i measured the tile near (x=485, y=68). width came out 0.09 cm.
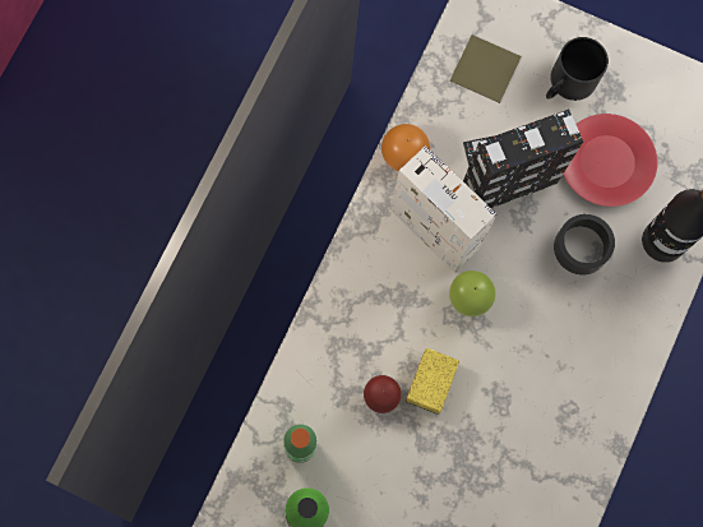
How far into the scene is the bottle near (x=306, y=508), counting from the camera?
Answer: 2.13 meters.
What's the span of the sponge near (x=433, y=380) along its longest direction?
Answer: 0.09 meters.
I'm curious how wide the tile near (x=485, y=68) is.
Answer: I think there's been a mix-up: it looks like 0.09 meters, not 0.09 cm.
